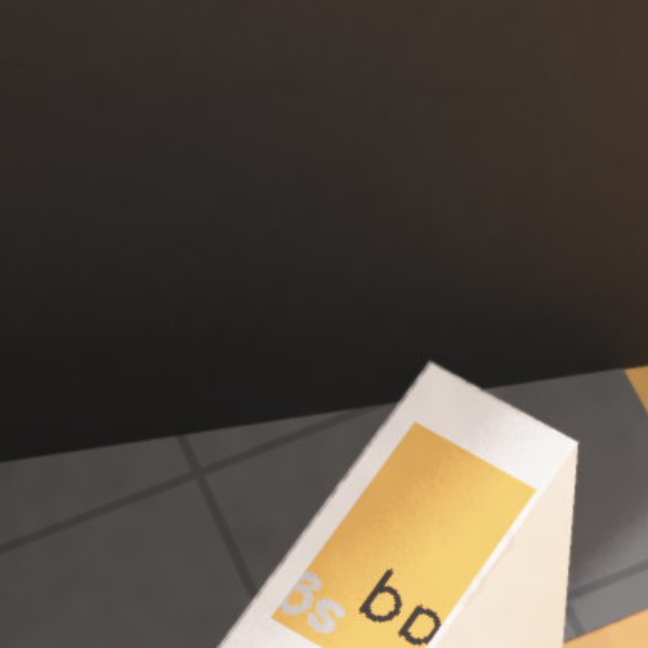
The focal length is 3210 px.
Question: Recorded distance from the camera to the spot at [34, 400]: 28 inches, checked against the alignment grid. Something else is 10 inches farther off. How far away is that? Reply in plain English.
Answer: It works out to 38 inches.

